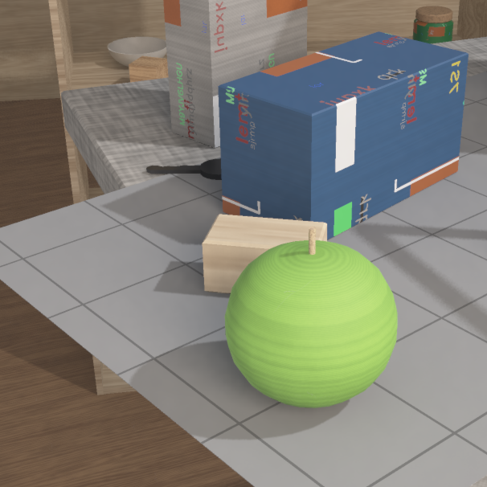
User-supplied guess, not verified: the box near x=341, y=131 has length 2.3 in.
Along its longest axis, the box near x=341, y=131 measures 5.7 in.
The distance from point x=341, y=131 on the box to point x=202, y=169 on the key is 4.7 in.
